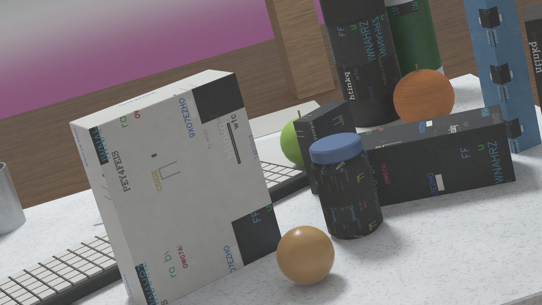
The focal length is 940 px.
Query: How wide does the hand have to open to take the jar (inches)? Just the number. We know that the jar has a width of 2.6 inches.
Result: 2.6
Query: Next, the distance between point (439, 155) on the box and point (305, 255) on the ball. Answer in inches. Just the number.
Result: 9.9
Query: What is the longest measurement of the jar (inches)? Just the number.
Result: 4.9
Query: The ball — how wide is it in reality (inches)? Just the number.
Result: 2.4
